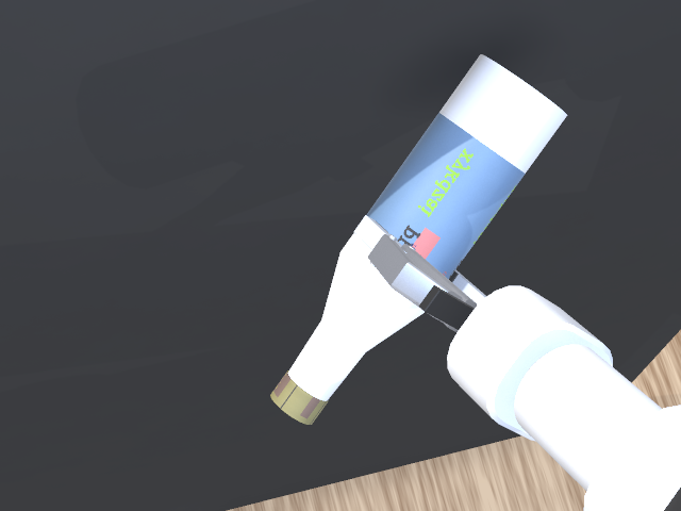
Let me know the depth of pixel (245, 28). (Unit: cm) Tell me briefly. Roughly 63.4 cm from the viewpoint.
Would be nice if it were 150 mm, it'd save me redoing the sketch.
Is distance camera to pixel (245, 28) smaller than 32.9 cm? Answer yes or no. No
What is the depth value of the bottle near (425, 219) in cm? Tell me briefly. About 69.7 cm from the camera.
